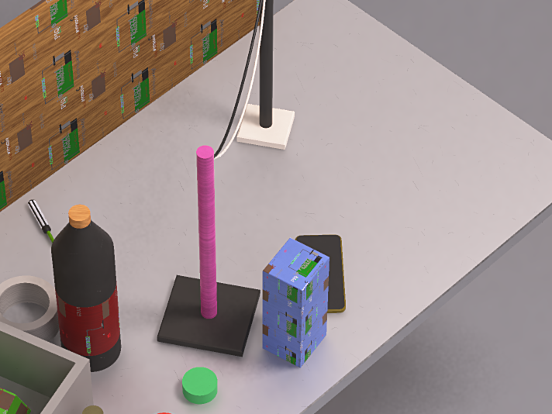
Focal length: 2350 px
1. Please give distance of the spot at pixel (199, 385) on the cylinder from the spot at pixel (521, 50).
1.66 metres
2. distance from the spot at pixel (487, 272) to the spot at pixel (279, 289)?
1.18 metres
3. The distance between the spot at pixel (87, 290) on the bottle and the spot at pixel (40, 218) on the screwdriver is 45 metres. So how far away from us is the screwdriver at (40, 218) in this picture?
3.61 metres
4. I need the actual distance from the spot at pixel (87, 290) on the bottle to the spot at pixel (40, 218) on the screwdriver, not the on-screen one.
About 0.35 metres, going by the photo. Is 45 metres a typo?
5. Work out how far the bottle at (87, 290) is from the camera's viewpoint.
3.29 metres
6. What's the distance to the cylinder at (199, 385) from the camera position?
3.4 metres
